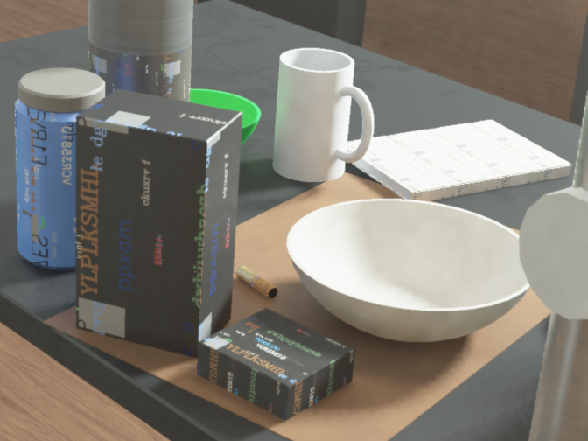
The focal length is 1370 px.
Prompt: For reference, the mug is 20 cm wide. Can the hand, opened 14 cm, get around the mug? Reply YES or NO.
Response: NO.

